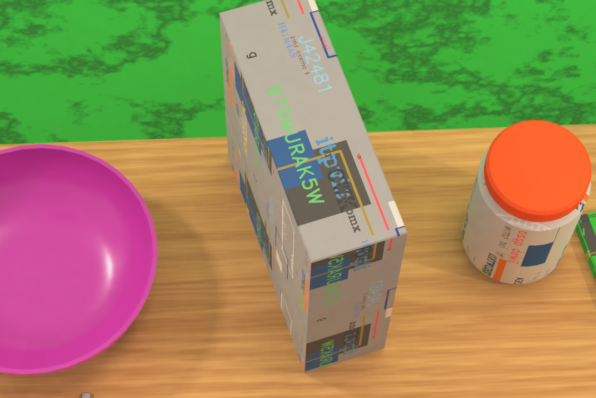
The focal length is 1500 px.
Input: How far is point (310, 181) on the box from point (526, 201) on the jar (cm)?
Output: 16.2 cm
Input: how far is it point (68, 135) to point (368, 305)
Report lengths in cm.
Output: 67.9 cm
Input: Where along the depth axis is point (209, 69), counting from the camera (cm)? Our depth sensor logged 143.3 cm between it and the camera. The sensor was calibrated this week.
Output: 143.3 cm
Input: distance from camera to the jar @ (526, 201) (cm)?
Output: 94.7 cm
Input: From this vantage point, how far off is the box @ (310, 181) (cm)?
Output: 86.1 cm
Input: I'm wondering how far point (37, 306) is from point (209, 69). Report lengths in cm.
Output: 45.5 cm
